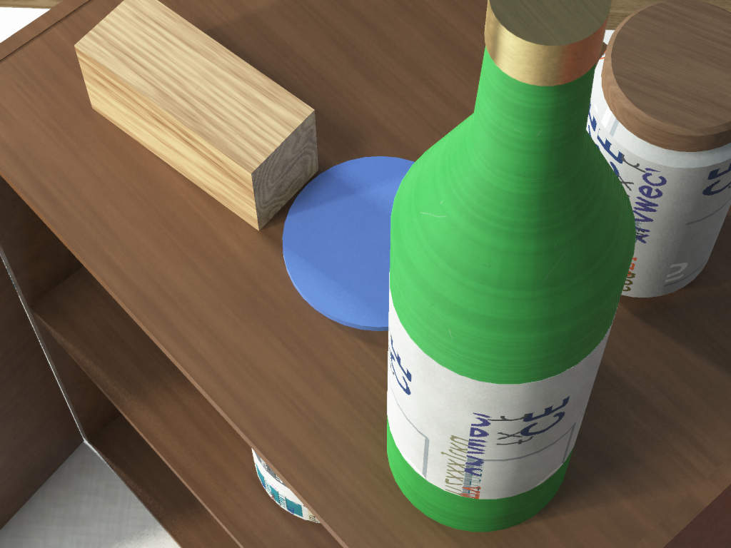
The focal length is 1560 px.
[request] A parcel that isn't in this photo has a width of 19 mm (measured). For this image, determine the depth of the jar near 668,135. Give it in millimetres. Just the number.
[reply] 565
